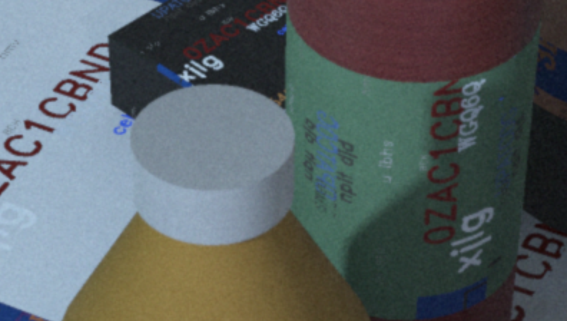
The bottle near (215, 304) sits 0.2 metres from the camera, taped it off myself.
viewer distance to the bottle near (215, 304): 0.2 metres
